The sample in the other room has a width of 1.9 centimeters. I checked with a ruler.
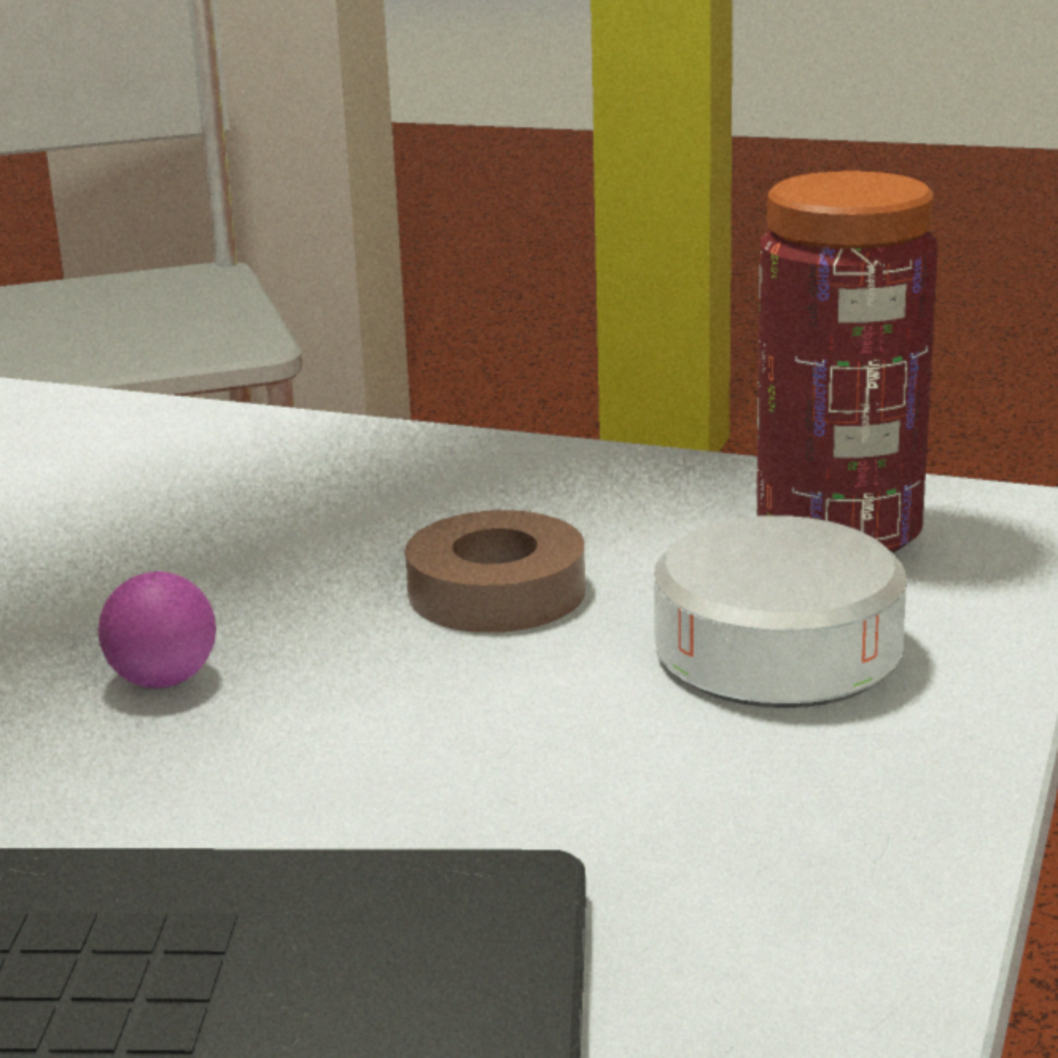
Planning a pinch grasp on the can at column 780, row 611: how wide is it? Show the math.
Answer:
Depth ≈ 60.4 cm
Endpoints: (654, 611), (904, 611)
Size in pixels = 904 - 654 = 250 px
Focal length ≈ 1820 px
Physical size = depth × size in pixels / focal length = 60.4 × 250 / 1820 = 8.3 cm
